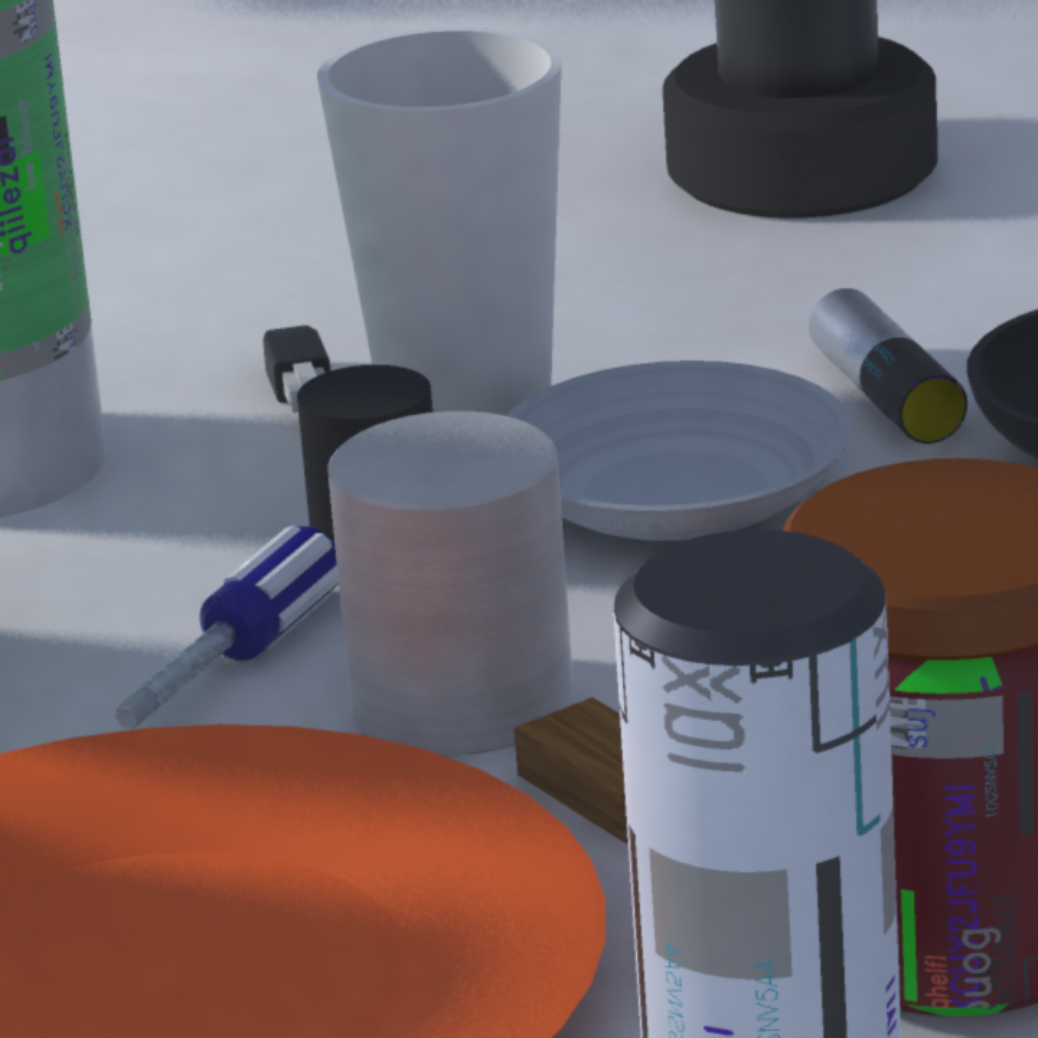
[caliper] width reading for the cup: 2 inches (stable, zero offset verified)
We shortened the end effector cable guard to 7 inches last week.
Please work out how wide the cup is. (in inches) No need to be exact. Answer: 2 inches wide.
